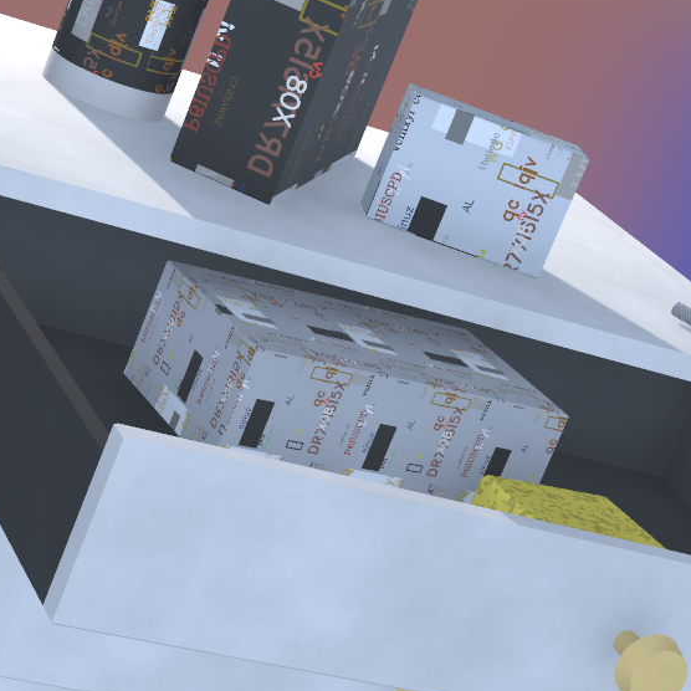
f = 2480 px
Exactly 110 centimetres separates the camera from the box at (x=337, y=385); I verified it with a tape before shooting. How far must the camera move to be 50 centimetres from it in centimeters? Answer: 60 centimetres
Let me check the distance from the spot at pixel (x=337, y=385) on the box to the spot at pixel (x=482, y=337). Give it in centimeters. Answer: 20.1 centimetres
